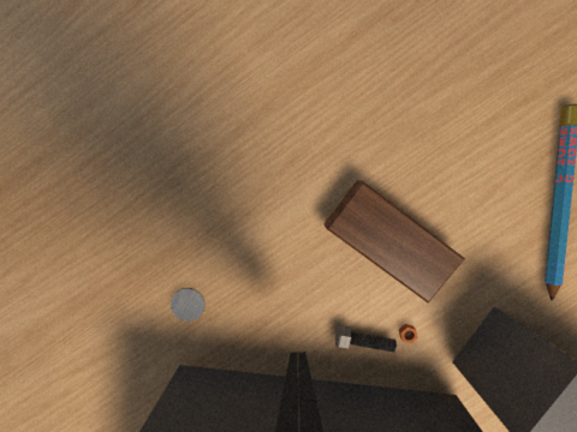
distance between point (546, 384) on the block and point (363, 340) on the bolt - 8.8 centimeters
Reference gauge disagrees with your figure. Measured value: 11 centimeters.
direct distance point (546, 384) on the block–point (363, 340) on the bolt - 11 centimeters
